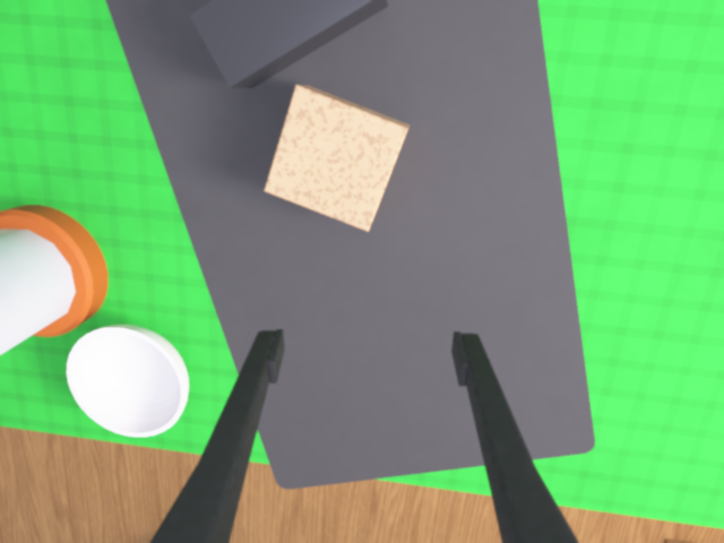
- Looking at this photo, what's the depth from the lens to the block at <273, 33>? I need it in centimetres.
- ~26 cm
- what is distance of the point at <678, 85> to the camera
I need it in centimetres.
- ~28 cm
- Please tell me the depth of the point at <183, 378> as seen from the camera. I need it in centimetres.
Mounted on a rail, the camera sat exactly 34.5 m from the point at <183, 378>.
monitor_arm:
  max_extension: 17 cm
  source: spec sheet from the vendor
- I think there's been a mix-up: it looks like 34.5 cm, not 34.5 m.
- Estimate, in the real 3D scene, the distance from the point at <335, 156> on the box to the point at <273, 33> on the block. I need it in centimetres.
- ~6.8 cm
